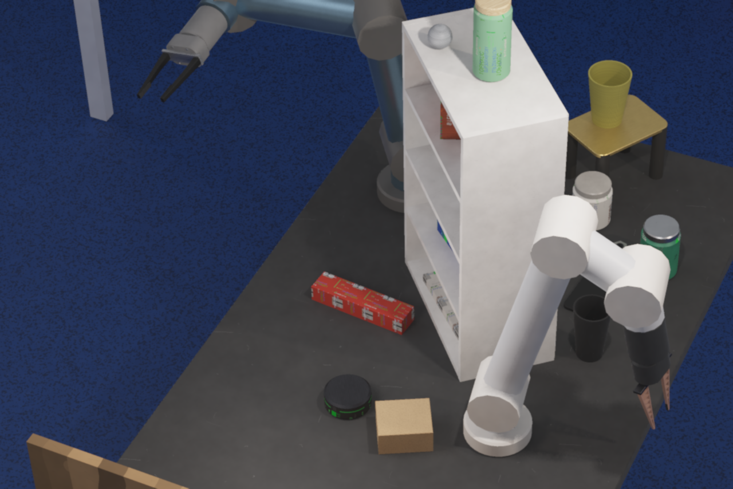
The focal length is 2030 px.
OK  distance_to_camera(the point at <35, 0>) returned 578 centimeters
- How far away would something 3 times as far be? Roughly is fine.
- It works out to 1734 centimeters.
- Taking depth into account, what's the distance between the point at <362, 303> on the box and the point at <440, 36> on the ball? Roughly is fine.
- It comes to 57 centimeters.
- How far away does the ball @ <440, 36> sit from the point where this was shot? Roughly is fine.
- That's 335 centimeters.
